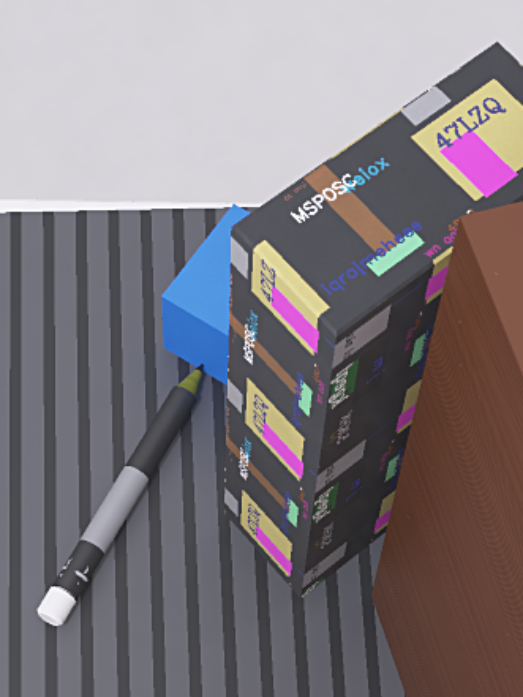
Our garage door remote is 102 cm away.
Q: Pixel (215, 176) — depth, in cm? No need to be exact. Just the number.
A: 160
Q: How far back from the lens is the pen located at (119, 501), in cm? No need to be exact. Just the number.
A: 58
